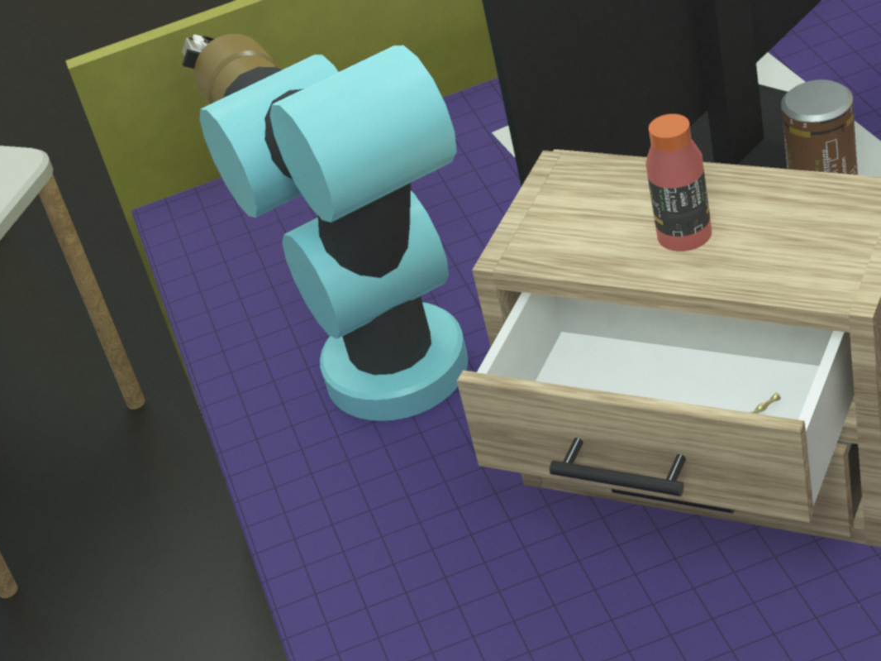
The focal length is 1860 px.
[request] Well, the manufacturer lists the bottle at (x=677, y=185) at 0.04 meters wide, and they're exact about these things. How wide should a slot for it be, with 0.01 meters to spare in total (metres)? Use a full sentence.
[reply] Going by the figure you gave, it's 0.05 meters.
